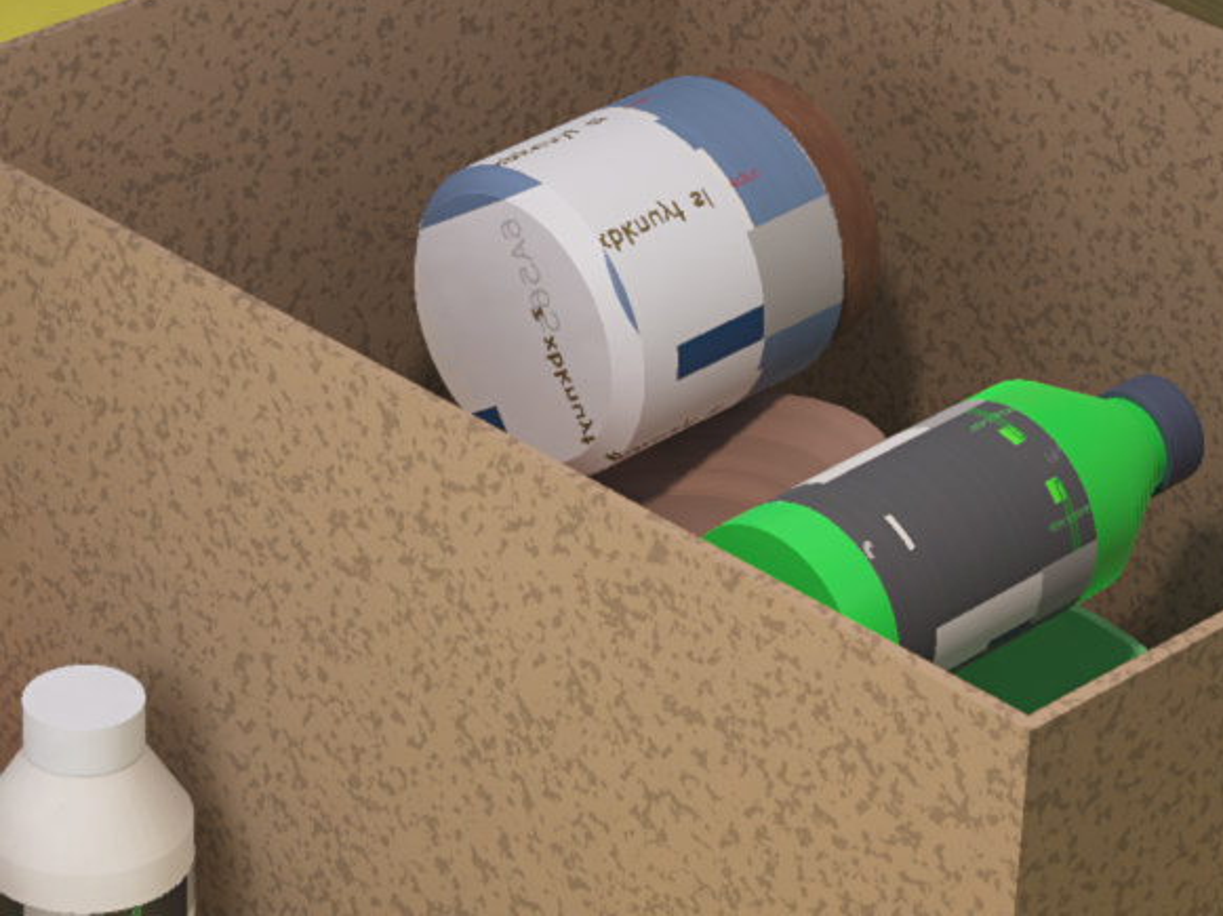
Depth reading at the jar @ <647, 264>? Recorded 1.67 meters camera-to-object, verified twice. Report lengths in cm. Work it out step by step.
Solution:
Depth ≈ 167.0 cm (from the question)
Answer: 167.0 cm
